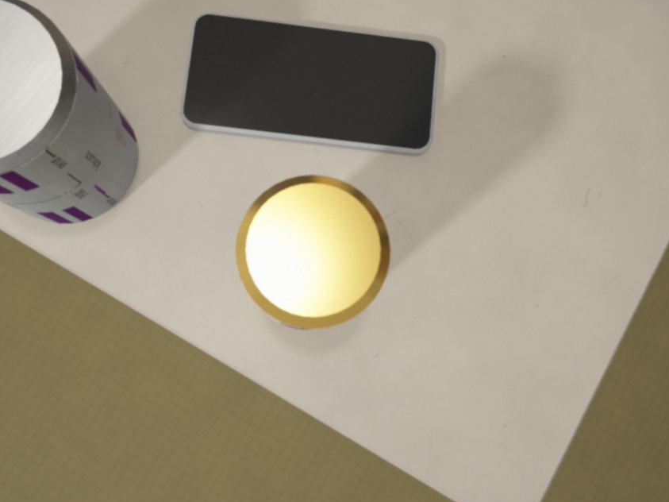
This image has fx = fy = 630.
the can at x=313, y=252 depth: 21 centimeters.
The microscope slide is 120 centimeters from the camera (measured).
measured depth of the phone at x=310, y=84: 34.9 centimeters.
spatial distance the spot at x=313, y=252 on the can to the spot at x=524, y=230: 18.6 centimeters.
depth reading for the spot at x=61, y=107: 23.6 centimeters.
